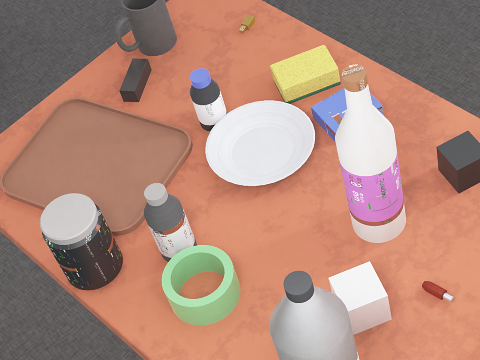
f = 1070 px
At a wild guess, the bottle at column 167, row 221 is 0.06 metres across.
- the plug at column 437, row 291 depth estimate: 1.41 metres
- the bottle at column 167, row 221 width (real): 0.05 metres
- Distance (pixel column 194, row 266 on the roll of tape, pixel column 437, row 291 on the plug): 0.34 metres
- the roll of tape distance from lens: 1.51 metres
